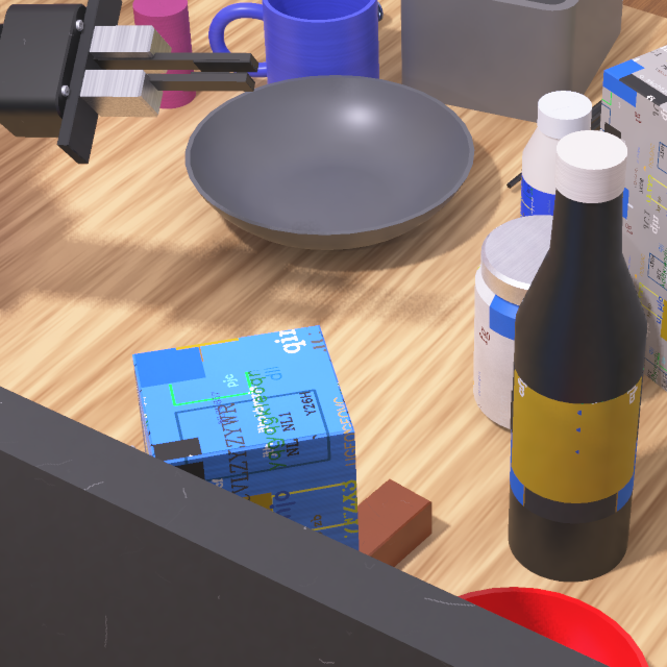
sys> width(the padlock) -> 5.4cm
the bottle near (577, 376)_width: 5.9cm
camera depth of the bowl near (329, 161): 118.6cm
